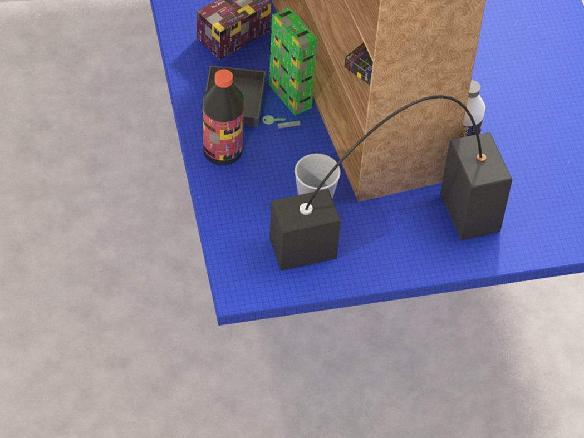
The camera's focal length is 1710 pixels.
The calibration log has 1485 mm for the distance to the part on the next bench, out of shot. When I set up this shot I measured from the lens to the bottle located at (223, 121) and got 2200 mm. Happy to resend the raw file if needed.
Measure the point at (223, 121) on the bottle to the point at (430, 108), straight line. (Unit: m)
0.27
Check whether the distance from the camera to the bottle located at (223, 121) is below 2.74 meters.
yes
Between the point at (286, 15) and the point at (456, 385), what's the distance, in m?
0.8
